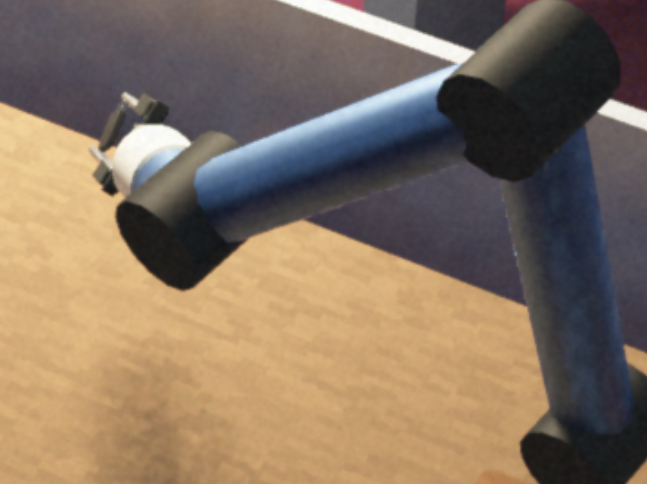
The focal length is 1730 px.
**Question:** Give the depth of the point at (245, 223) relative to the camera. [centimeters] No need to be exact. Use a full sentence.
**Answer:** Relative to the camera, the point at (245, 223) sits at a depth of 126 centimetres.

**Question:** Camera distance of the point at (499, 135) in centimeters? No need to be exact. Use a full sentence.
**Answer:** The camera depth at the point at (499, 135) is 111 centimetres.

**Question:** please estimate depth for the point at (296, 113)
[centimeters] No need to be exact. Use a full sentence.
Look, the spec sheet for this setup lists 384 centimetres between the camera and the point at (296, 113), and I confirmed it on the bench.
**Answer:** Along the camera's viewing axis, the point at (296, 113) is 384 centimetres out.

